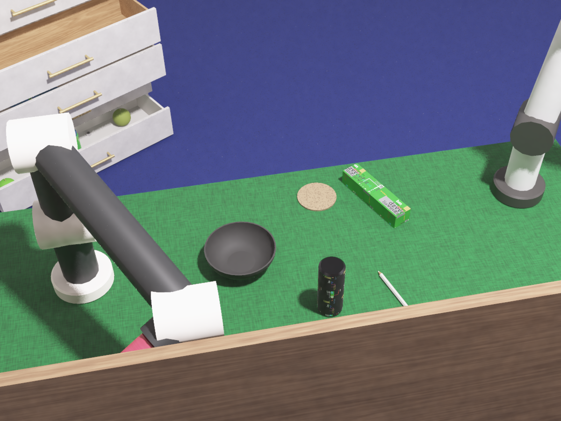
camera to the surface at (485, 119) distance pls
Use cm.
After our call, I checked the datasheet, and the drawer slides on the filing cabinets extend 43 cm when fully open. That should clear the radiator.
304.3

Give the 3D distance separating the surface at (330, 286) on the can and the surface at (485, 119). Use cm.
182.3

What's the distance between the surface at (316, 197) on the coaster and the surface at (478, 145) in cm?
136.9

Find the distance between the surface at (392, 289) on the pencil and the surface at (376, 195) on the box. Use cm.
25.2

